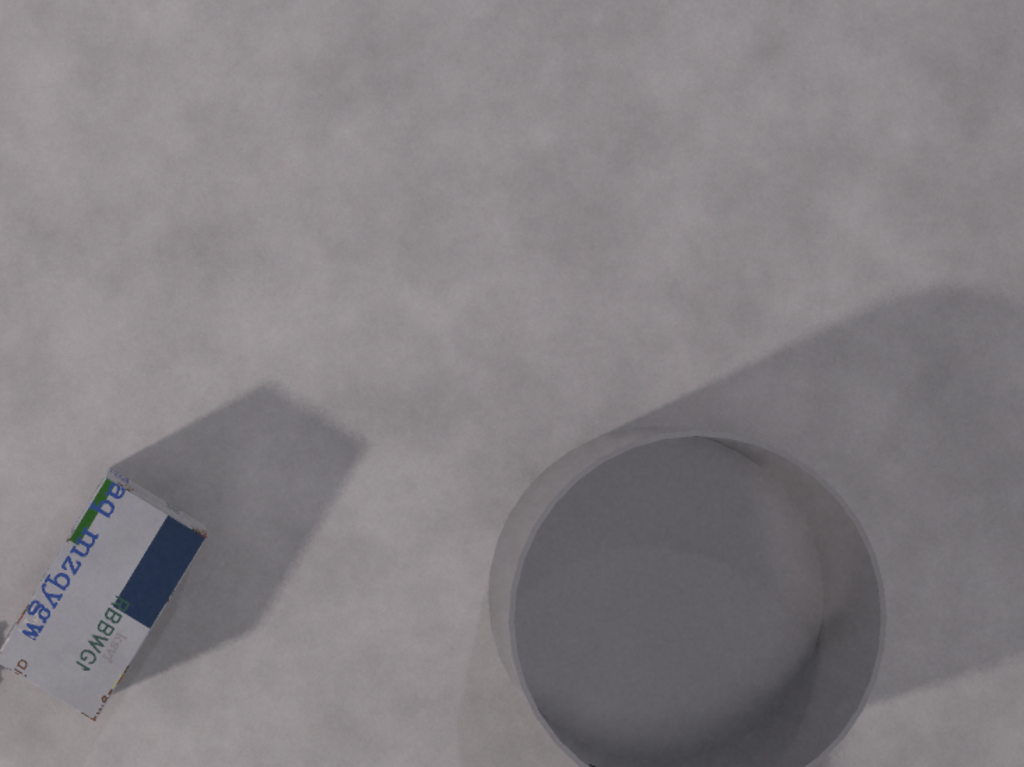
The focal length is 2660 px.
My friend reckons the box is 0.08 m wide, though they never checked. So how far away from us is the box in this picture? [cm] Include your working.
Real size ~ 6.4 cm
Edges: (51, 563), (152, 625)
Apparent size = sqrt((152 - 51)**2 + (625 - 563)**2) = 119 px
Depth = focal length * real size / apparent size = 2660 * 6.4 / 119 = 143.1 cm
